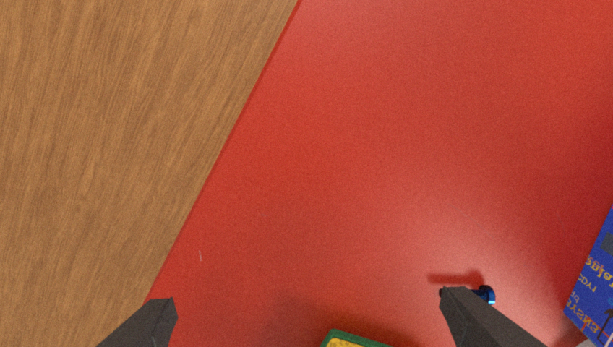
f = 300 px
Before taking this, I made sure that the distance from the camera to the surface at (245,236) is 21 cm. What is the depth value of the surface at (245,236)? 21 cm.
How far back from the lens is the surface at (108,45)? Depth: 113 cm.
